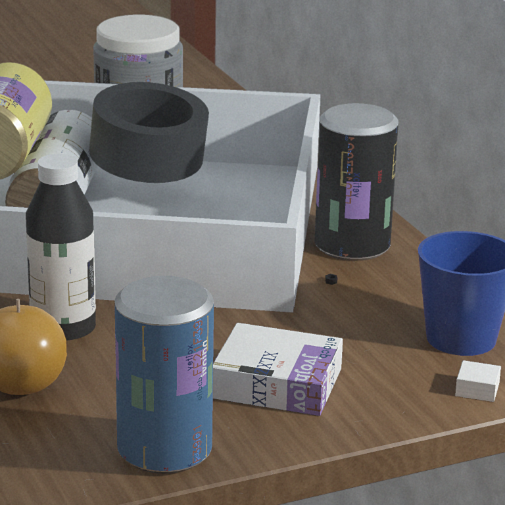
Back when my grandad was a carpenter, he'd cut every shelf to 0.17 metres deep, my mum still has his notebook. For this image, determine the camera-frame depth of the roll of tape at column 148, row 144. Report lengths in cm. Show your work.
Real size: about 10.2 cm
Edge pixels: (91, 125), (205, 139)
Size in the image = sqrt((205 - 91)^2 + (139 - 125)^2) = 115 px
Focal length: about 1660 px
Distance from the camera = focal length * real size / size in the image = 1660 * 10.2 / 115 = 147.2 cm
